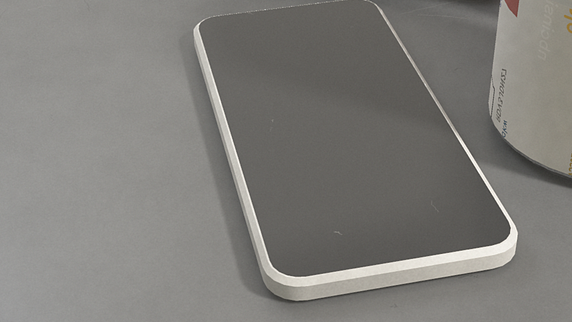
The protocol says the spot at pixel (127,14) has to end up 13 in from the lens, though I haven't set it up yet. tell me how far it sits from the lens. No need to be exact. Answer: 16 in.
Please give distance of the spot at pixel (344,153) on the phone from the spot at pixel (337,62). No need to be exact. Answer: 2 in.
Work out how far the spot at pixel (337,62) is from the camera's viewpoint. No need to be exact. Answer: 14 in.
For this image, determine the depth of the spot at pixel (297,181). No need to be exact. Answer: 12 in.
